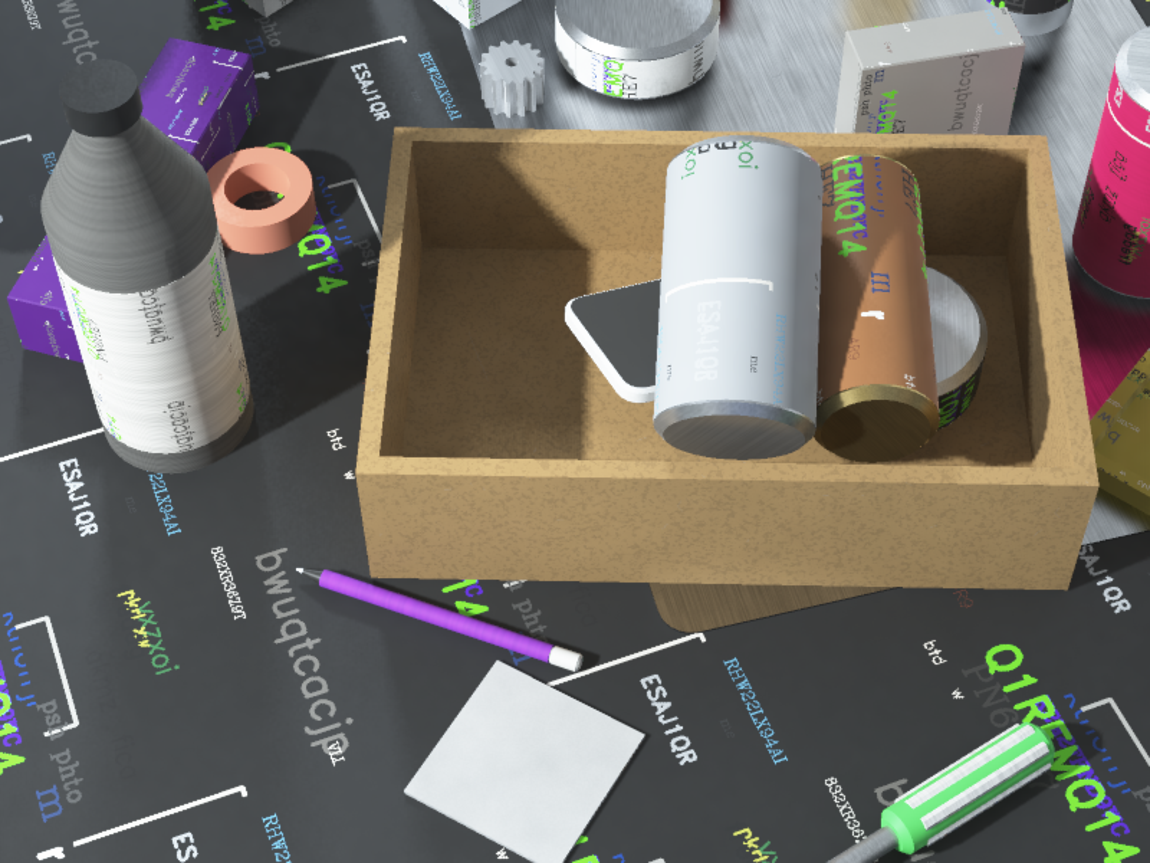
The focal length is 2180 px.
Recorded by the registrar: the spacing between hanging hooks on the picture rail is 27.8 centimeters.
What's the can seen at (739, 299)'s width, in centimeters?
6.4
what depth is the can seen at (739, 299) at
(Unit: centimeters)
86.9
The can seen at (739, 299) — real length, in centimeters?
13.3
